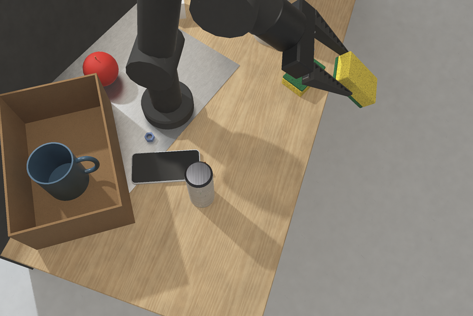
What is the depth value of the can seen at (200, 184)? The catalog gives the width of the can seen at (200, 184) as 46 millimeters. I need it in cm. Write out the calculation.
Physical size ≈ 4.6 cm (given)
Endpoints: (187, 187), (213, 181)
Size in pixels = √((213 - 187)² + (187 - 181)²) = 27 px
Focal length ≈ 410 px
Depth = focal length · physical size / size in pixels = 410 · 4.6 / 27 = 69.9 cm
